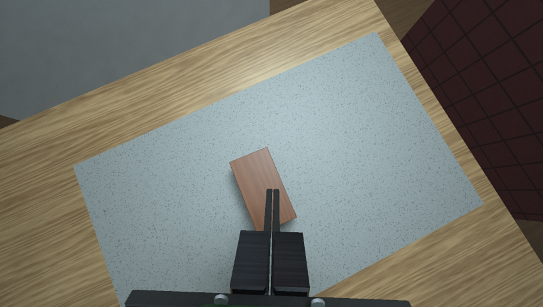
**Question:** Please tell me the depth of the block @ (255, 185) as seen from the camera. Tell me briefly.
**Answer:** The block @ (255, 185) sits about 22.7 cm away.

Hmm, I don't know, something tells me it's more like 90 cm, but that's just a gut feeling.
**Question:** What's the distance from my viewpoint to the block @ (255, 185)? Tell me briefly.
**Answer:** The block @ (255, 185) sits about 22.7 cm away.

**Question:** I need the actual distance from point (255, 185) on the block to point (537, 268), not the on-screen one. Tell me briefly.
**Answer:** The distance is about 32.1 cm.

